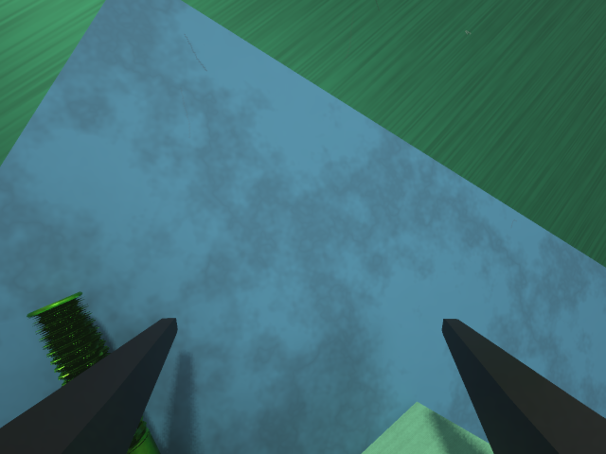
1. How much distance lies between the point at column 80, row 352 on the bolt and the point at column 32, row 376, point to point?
About 1.9 centimeters apart.
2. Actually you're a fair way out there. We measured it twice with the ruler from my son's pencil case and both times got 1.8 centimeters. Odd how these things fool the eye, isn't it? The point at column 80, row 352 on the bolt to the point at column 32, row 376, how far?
1.8 centimeters, going by the figure you gave.
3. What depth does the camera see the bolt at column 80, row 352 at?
It's 7.7 centimeters away.
